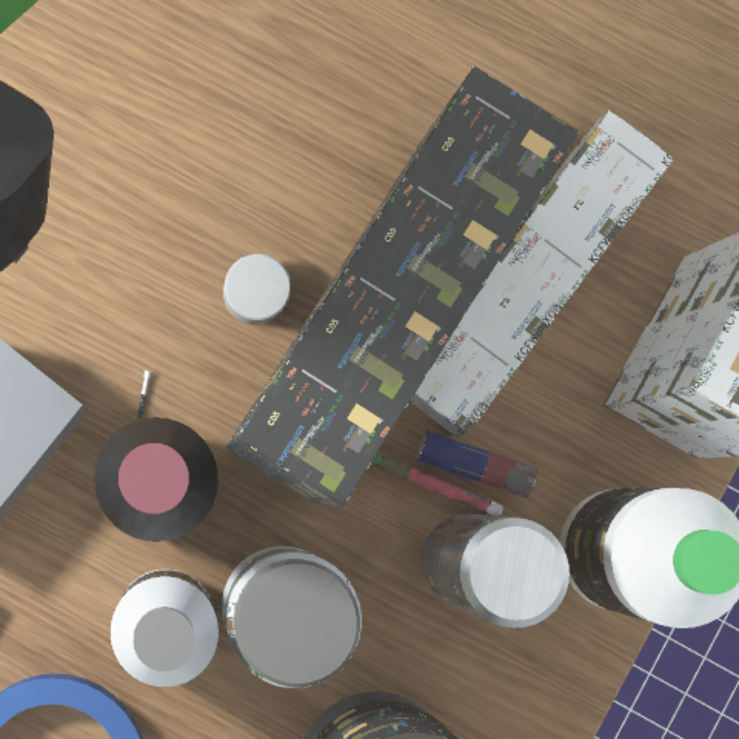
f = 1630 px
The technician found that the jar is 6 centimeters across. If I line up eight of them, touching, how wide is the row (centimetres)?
48 centimeters.
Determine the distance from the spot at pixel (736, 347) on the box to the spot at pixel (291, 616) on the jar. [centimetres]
23 centimeters.
